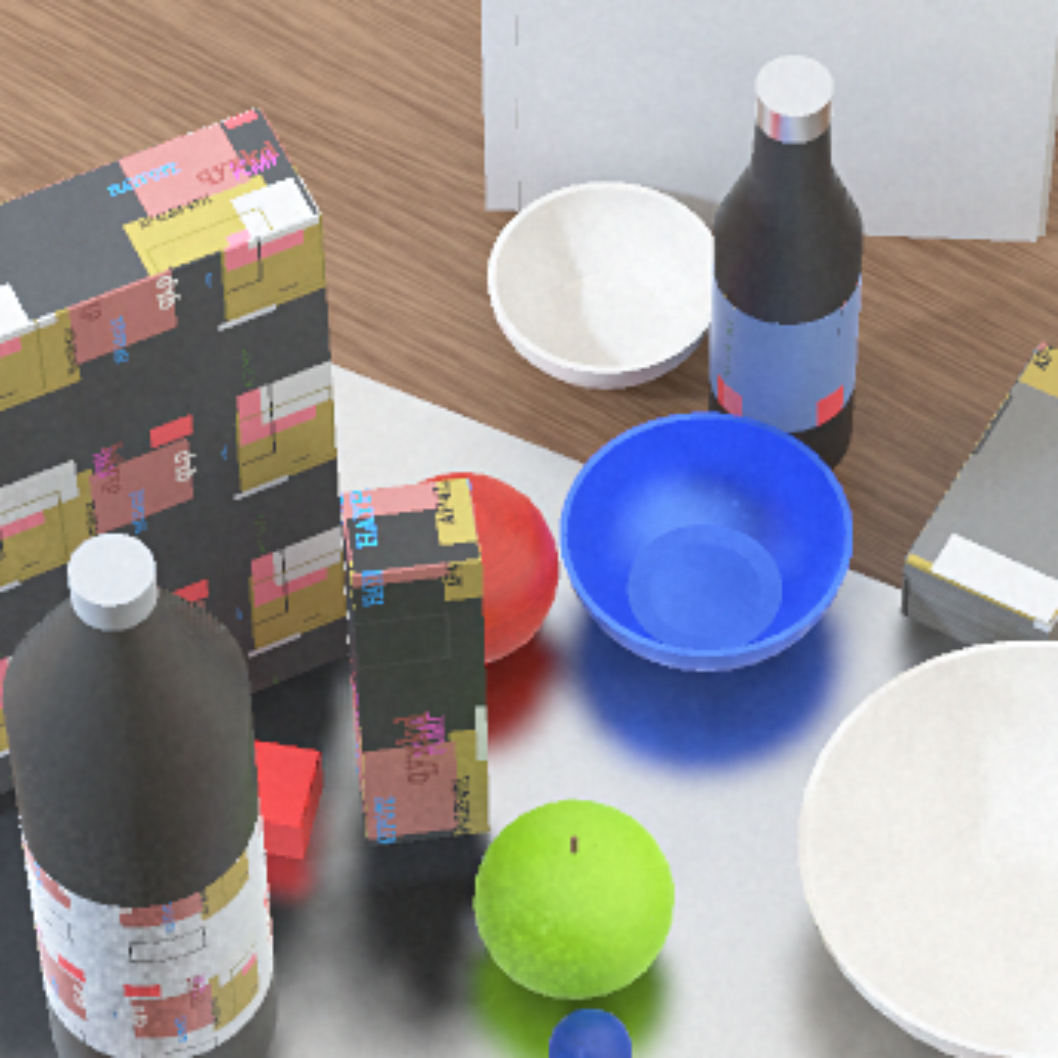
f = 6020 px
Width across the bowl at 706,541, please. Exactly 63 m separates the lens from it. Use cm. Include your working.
63 m can't be right, so I'll go by the picture.
Distance ≈ 243.9 cm
Endpoints: (576, 476), (829, 602)
Size in the image = √((829 − 576)² + (602 − 476)²) = 283 px
True size = distance × size in the image / focal length = 243.9 × 283 / 6020 = 11.5 cm
